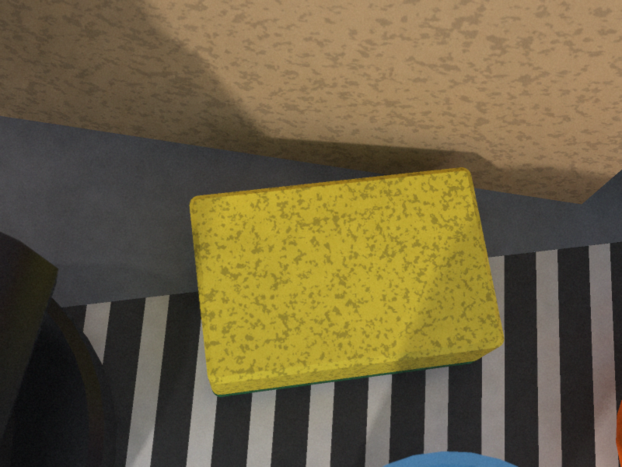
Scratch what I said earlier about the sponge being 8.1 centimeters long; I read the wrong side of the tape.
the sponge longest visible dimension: 9.6 centimeters
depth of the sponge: 28.3 centimeters
